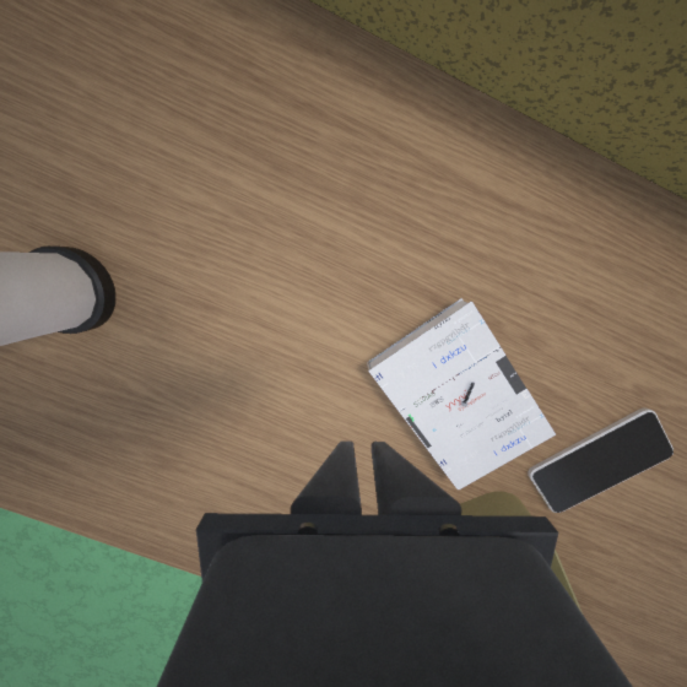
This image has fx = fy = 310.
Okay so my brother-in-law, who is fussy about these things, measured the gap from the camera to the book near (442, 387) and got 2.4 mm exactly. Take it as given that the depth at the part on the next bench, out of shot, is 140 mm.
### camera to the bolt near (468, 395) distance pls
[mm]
Around 322 mm

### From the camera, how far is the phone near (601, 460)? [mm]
Around 367 mm

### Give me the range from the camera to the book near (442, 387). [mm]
It looks closer to 325 mm, so I'd double-check that 2.4 mm.

